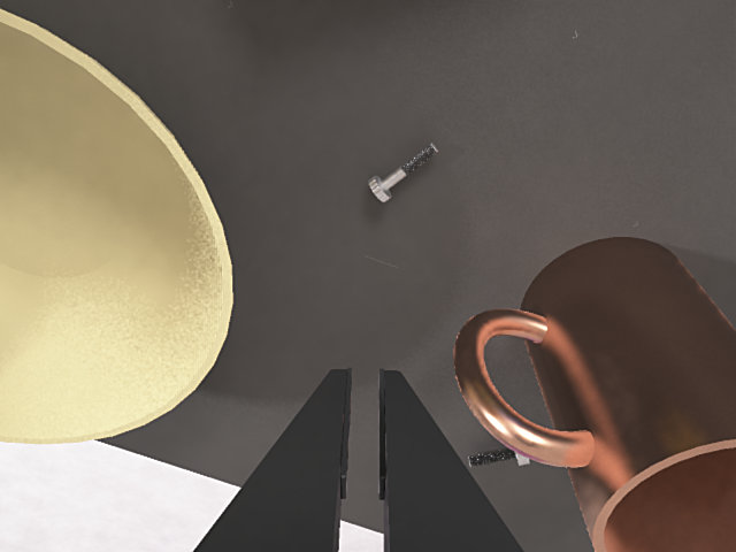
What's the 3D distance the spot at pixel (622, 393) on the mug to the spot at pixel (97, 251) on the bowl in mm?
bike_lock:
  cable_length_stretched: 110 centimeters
~189 mm
